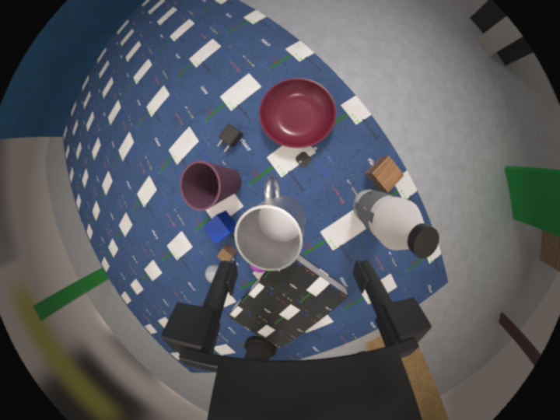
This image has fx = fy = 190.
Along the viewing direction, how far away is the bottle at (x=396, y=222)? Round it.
6 inches.
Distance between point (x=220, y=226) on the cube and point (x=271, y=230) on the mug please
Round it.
4 inches.
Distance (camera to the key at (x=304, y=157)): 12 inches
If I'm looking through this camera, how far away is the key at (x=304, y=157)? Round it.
12 inches.
